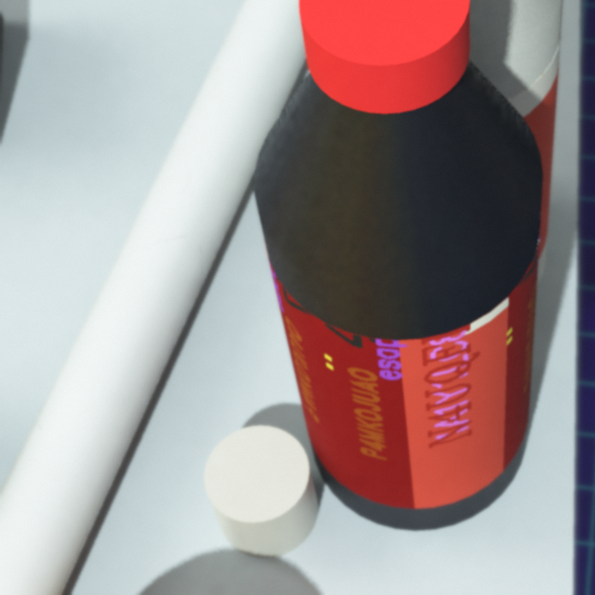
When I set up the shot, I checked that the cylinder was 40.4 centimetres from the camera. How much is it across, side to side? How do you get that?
Depth = 40.4 cm (your figure)
Edge pixels: (212, 504), (311, 479)
Apparent size = sqrt((311 - 212)**2 + (504 - 479)**2) = 102 px
Focal length ~ 1450 px
Real size = depth * apparent size / focal length = 40.4 * 102 / 1450 = 2.8 cm
